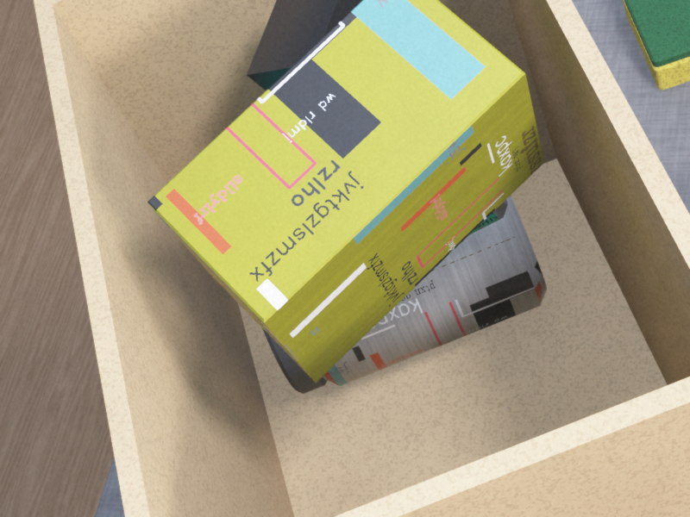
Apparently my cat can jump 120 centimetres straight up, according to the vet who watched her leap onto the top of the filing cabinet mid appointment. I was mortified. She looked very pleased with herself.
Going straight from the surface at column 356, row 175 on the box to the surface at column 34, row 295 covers 128 centimetres.
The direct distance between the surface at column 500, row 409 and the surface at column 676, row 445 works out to 26 centimetres.
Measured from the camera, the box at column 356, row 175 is 52 centimetres away.
